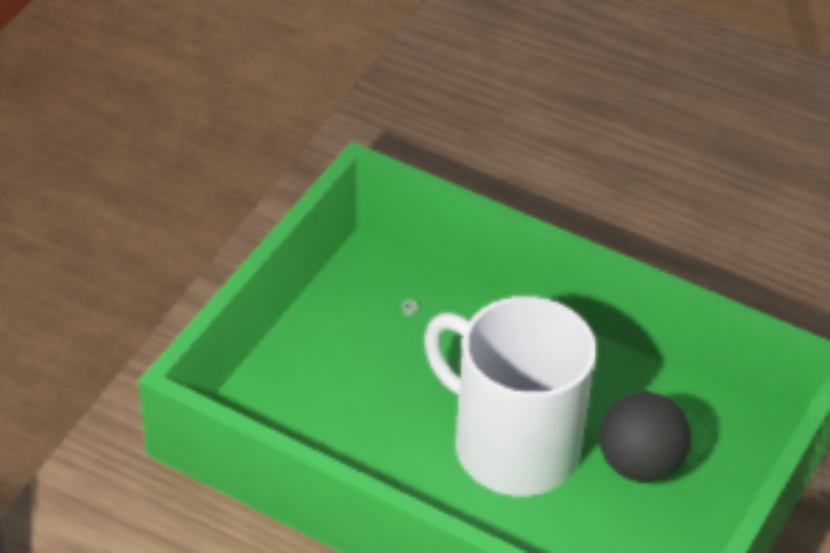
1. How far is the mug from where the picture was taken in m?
1.26m
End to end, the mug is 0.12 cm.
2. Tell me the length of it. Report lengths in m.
Roughly 0.12m. The 0.12 cm figure must have the wrong number or unit.
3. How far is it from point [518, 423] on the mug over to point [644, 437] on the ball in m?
0.08m
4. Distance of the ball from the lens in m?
1.28m
